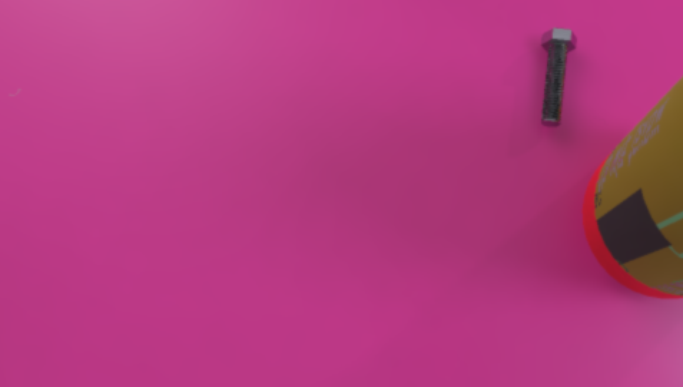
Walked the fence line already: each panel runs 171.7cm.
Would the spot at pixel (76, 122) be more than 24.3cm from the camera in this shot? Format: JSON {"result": false}
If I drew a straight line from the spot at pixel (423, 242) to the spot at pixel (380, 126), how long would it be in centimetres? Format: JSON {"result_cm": 3.9}
